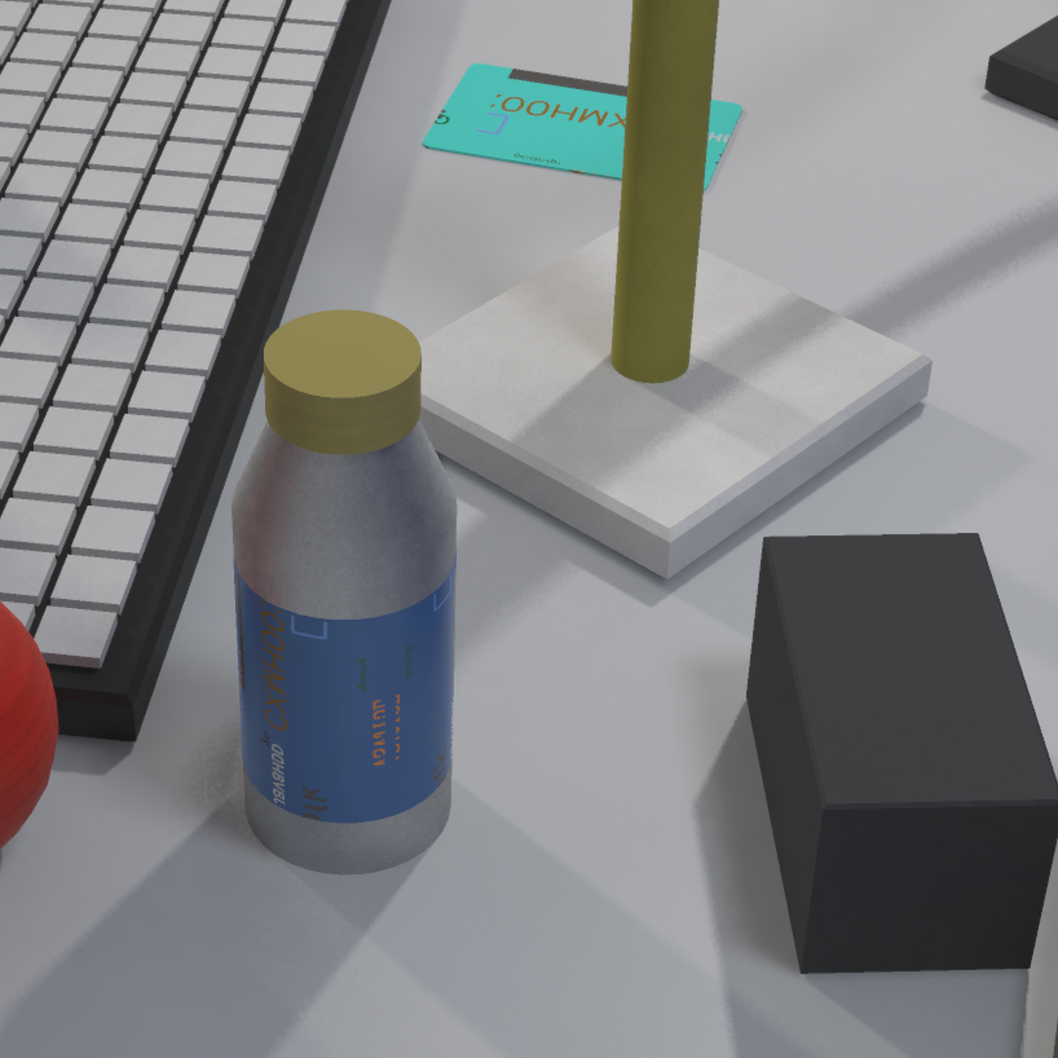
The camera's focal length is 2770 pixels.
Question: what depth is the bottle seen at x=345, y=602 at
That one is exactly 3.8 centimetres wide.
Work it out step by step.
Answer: Physical size ≈ 3.8 cm (your figure)
Endpoints: (236, 591), (454, 591)
Size in pixels = 454 − 236 = 218 px
Depth = focal length × physical size ÷ size in pixels = 2770 × 3.8 ÷ 218 = 48.3 cm
